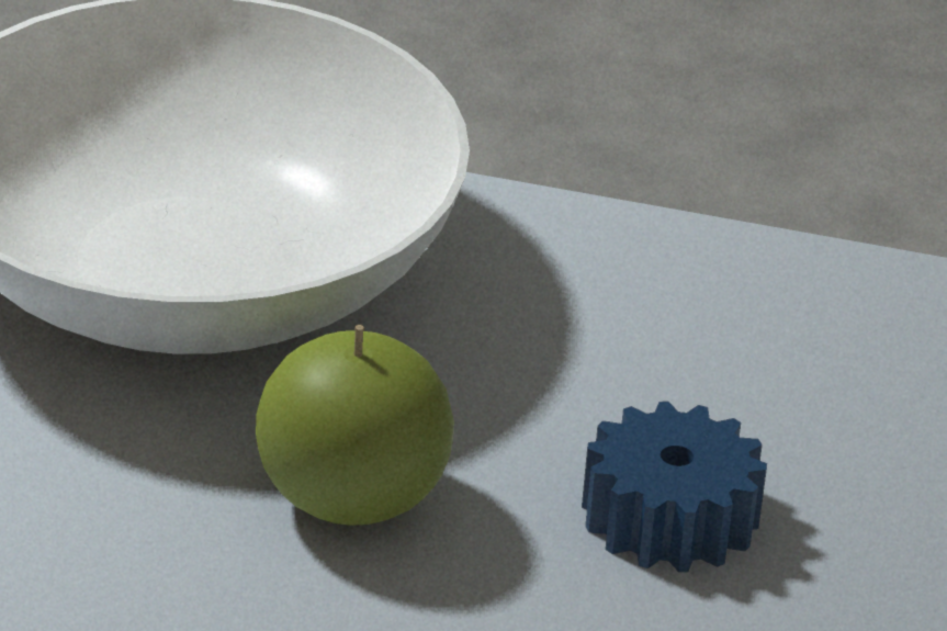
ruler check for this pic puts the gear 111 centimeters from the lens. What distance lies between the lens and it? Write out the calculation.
Distance from the camera ≈ 111.0 cm (as stated)
So the depth is 111.0 cm.
